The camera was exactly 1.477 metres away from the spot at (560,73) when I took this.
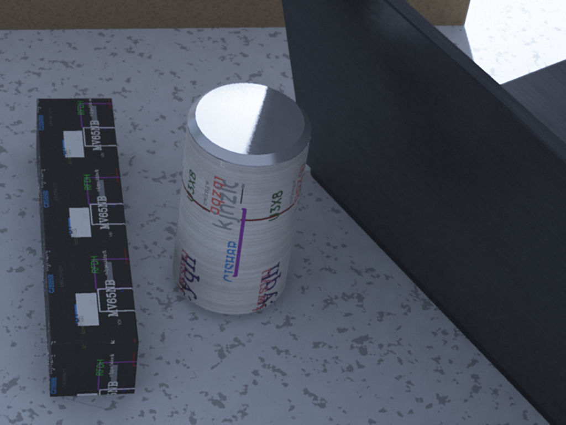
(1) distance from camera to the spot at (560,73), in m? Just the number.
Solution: 1.477
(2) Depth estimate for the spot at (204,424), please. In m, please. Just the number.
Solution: 1.152
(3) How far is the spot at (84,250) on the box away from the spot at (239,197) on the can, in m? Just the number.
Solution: 0.13
